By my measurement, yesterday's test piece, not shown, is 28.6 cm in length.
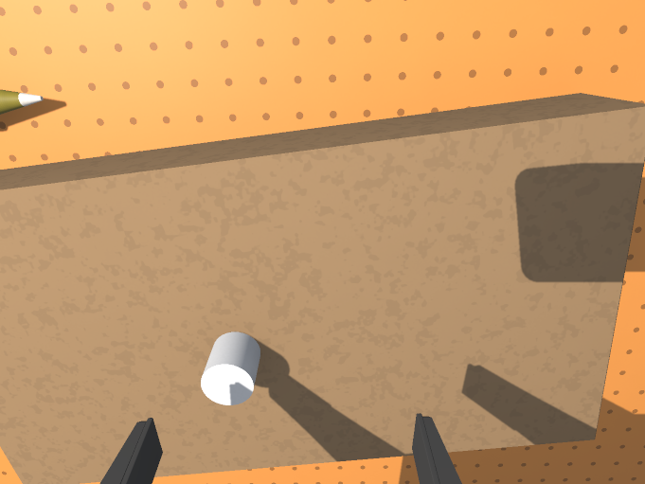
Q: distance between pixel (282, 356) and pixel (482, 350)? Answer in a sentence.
It's about 7.4 cm.

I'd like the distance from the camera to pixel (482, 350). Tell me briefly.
Depth: 16 cm.

